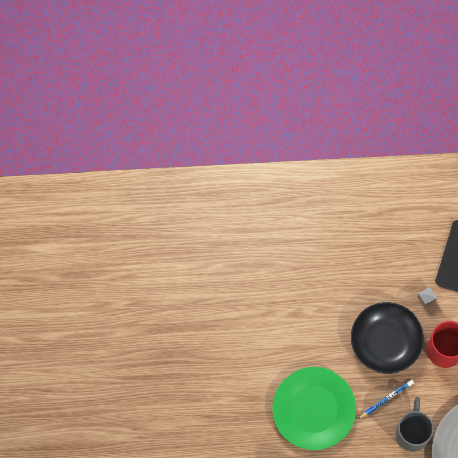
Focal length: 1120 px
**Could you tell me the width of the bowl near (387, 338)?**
0.16 meters

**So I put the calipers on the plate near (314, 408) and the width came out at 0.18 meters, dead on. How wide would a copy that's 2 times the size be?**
0.36 meters

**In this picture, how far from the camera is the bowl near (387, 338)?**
2.51 meters

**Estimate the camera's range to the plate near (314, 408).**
2.45 meters

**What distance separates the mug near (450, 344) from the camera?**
2.5 meters

